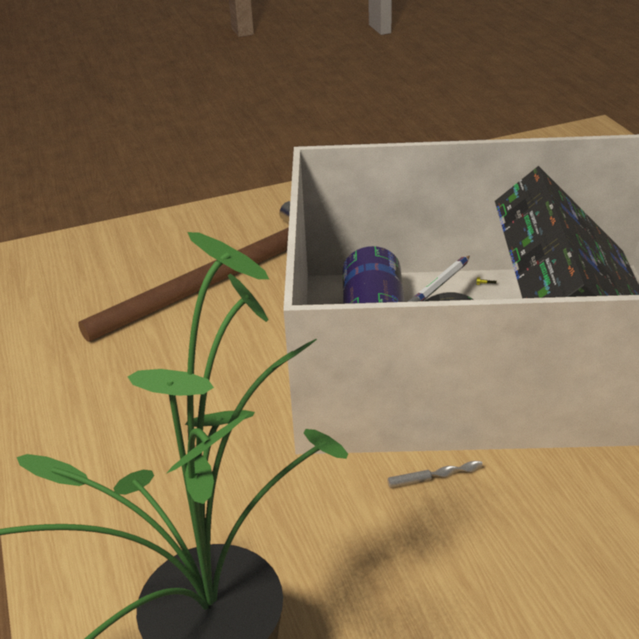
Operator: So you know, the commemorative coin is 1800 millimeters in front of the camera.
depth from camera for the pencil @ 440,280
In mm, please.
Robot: 989 millimeters.
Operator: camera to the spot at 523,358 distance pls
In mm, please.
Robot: 803 millimeters.
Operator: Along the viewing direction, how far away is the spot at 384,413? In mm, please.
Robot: 843 millimeters.
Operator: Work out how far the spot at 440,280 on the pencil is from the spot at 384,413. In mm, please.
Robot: 206 millimeters.
